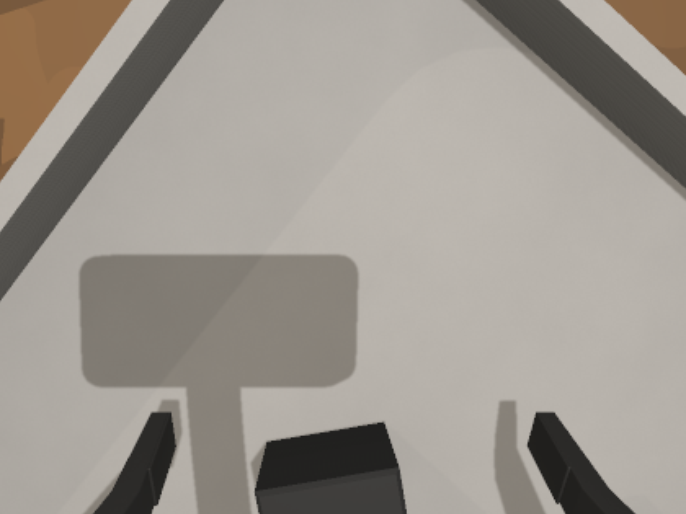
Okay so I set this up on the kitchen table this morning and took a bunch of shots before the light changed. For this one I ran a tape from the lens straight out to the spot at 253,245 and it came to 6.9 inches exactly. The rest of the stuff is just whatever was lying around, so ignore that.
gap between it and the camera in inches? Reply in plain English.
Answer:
I'll go with the given 6.9 inches.
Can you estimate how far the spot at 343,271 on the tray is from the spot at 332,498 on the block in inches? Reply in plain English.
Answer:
2.8 inches
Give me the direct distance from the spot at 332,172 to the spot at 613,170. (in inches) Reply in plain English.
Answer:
Straight line: 3.7 inches.
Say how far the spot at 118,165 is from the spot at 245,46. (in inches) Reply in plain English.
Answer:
It comes to 2.2 inches.
